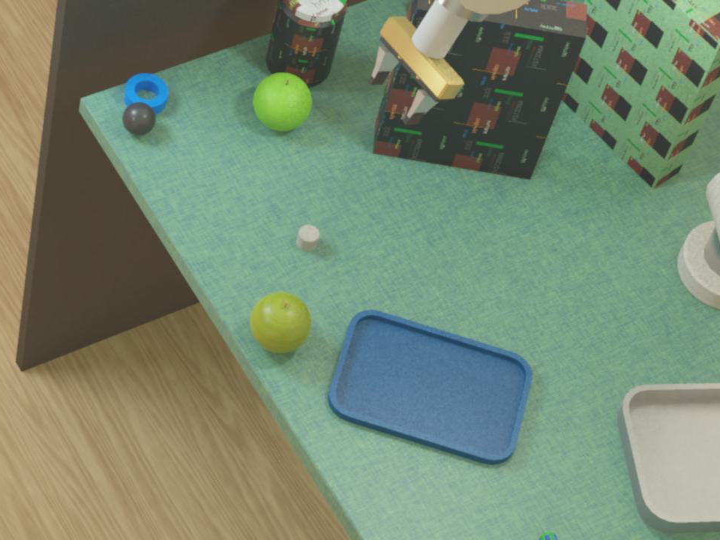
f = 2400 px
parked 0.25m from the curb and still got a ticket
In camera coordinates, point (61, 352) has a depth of 3.68m.
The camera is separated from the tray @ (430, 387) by 2.9m.
